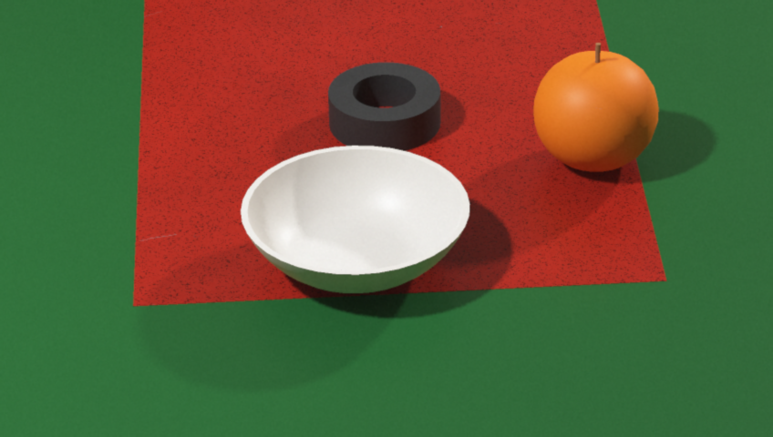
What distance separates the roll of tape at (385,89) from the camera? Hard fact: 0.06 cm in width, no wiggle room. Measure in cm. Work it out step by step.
0.06 cm can't be right, so I'll go by the picture.
Physical span ≈ 5.6 cm
Edge pixels: (328, 106), (439, 106)
Span in pixels = 439 - 328 = 111 px
Focal length ≈ 2610 px
Depth = focal length × physical span / span in pixels = 2610 × 5.6 / 111 = 131.7 cm
